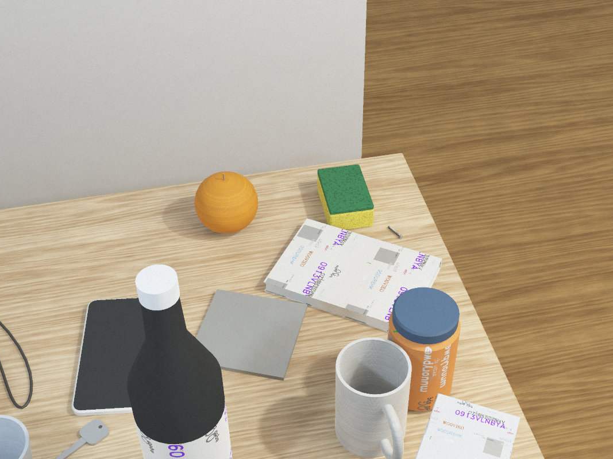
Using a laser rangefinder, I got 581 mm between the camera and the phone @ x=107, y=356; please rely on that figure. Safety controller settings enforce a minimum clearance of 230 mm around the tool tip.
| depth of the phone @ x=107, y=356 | 581 mm. |
